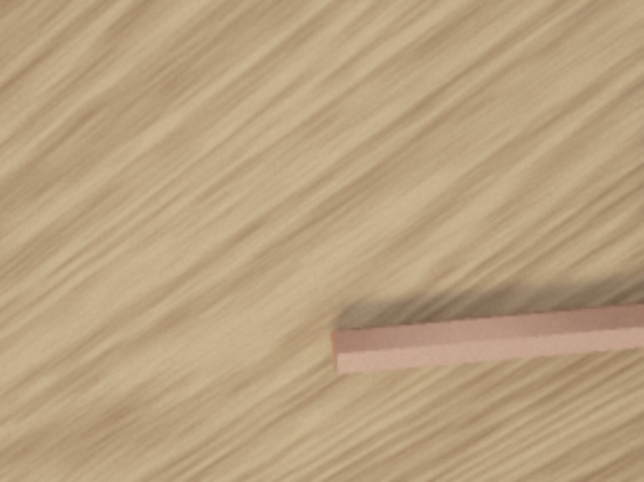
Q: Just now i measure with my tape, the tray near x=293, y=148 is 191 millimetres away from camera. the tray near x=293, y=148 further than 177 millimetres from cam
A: Yes
